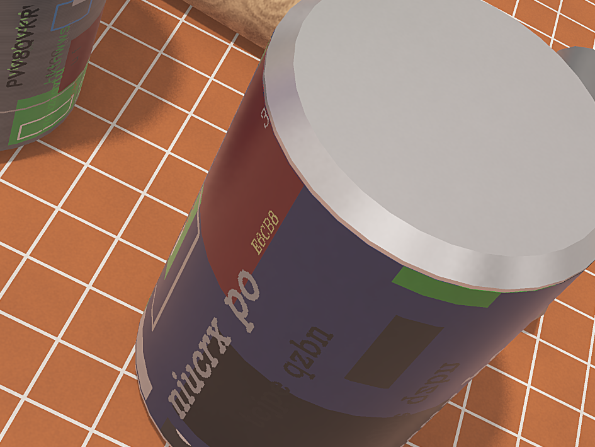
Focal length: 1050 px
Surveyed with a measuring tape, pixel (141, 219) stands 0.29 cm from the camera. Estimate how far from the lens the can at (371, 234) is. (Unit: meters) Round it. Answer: 0.17 m, roughly.
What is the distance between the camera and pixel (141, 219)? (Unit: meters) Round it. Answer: That 0.29 cm doesn't fit this picture. I'd estimate 0.29 m.
